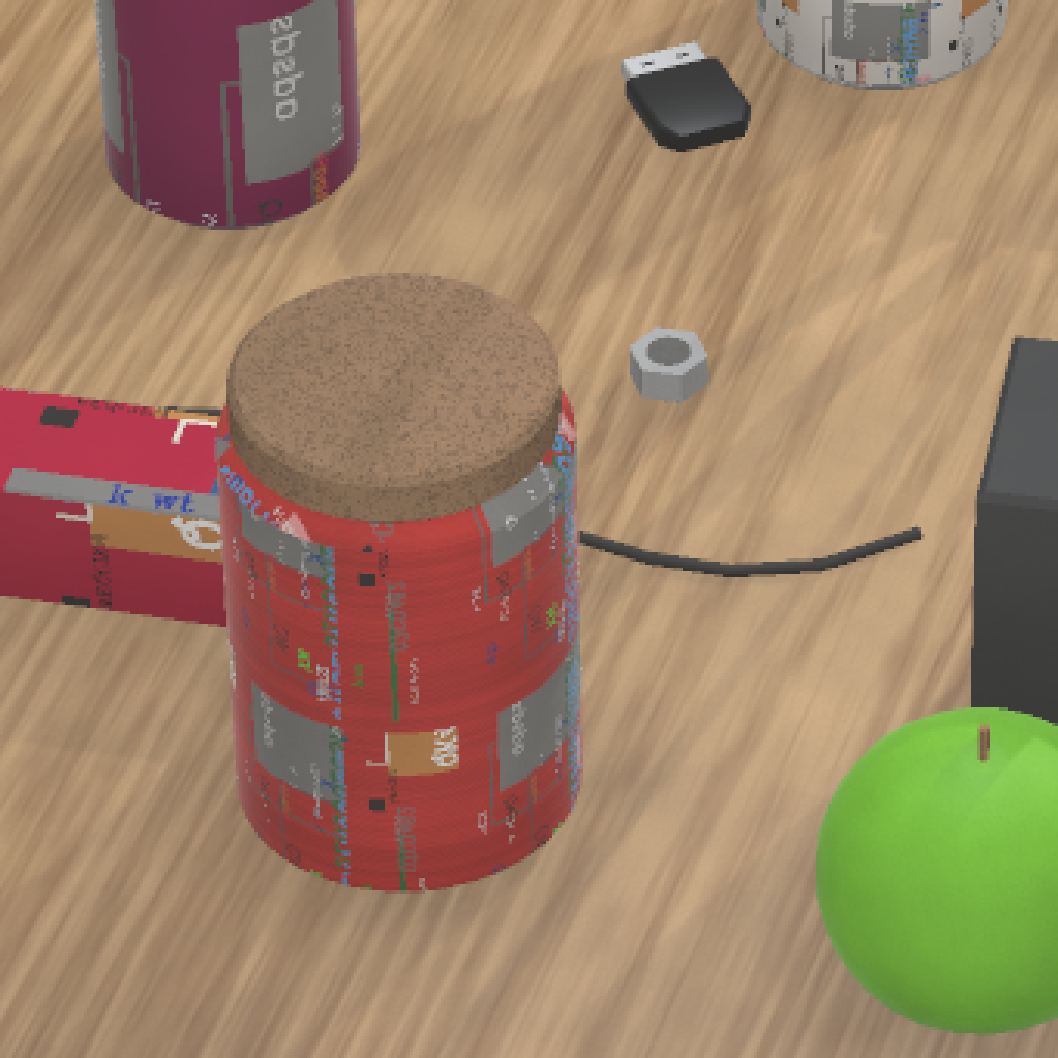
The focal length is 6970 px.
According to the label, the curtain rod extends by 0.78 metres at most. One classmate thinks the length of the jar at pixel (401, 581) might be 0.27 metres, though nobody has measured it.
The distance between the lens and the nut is 1.94 metres.
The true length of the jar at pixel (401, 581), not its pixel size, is 0.16 metres.
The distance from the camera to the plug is 2.03 metres.
